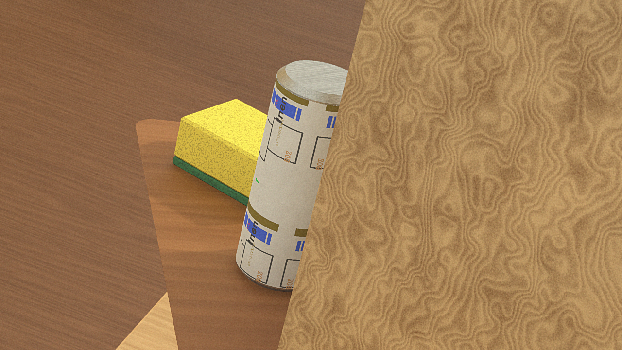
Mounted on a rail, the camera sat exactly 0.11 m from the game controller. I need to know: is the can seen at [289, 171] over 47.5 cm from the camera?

yes

